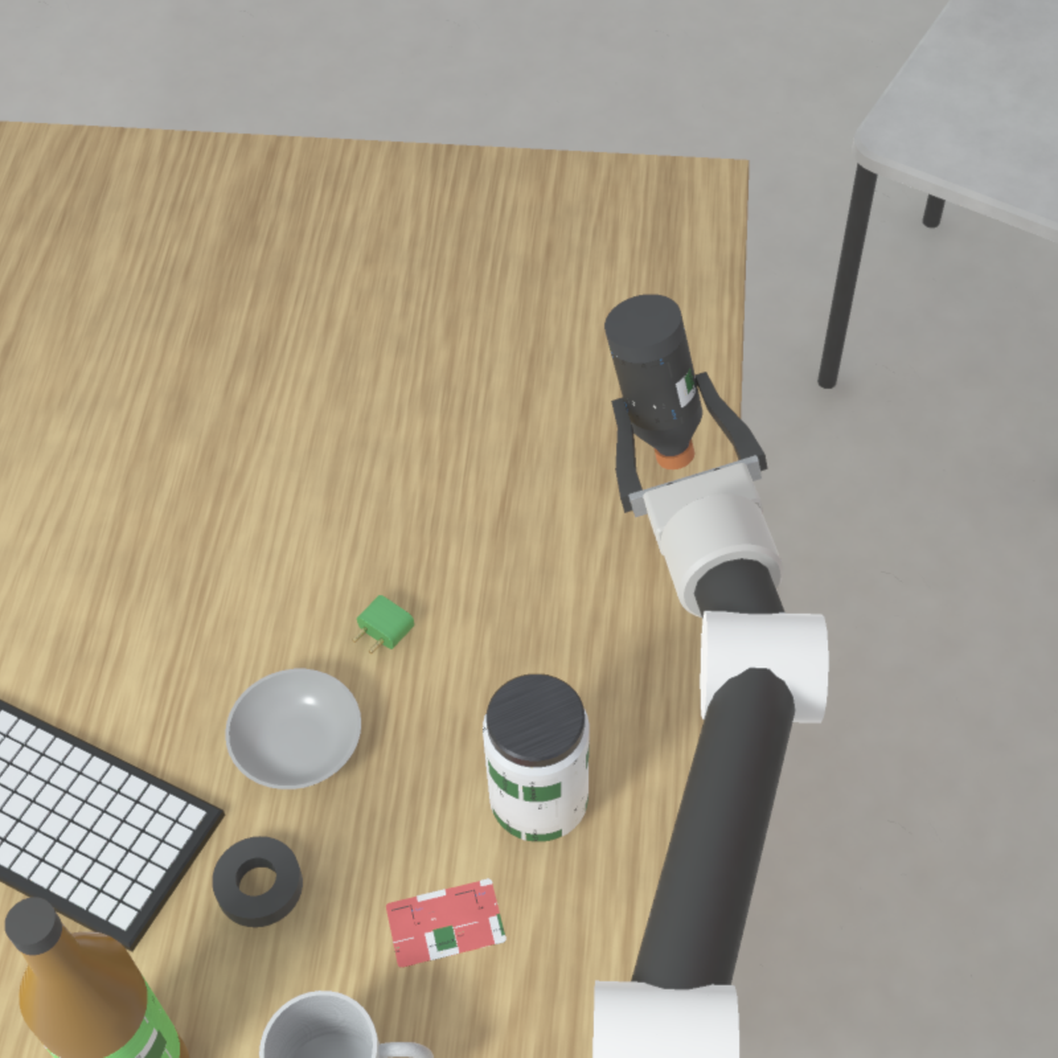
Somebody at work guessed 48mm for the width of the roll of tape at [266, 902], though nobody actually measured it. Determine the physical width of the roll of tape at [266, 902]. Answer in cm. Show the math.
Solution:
Depth: about 130.4 cm
Opposite edges: (217, 901), (297, 862)
Apparent size = sqrt((297 - 217)^2 + (901 - 862)^2) = 89 px
Focal length: about 1660 px
True size = depth * apparent size / focal length = 130.4 * 89 / 1660 = 7.0 cm
